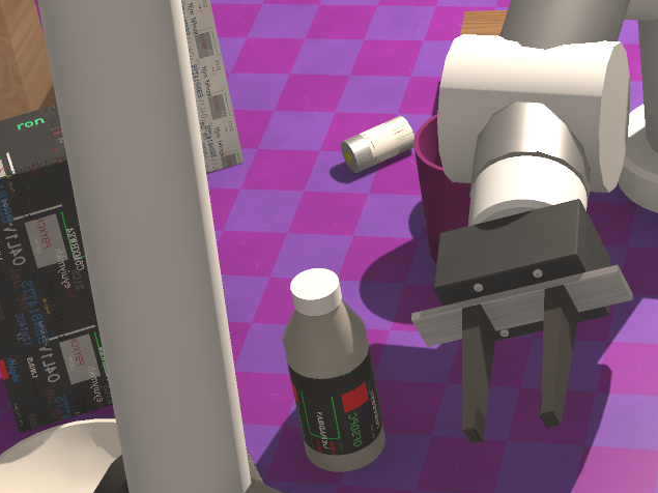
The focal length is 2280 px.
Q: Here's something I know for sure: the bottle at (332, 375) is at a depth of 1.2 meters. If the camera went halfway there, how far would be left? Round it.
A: 0.6 meters.
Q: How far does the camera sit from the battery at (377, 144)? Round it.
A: 1.44 meters.
